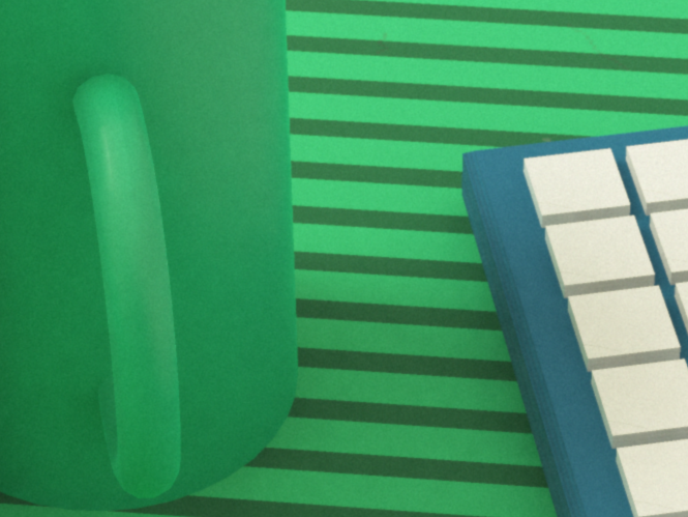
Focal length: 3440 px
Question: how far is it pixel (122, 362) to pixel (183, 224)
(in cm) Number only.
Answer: 4

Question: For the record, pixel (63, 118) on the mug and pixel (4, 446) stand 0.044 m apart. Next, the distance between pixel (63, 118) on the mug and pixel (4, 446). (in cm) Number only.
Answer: 4.4

